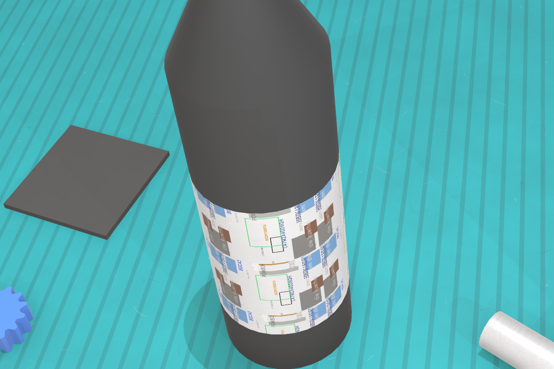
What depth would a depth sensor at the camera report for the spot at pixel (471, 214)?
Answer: 72.6 cm
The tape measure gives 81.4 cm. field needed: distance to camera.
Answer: 81.4 cm
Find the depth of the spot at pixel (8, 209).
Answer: 87.4 cm
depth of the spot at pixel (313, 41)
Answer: 55.4 cm
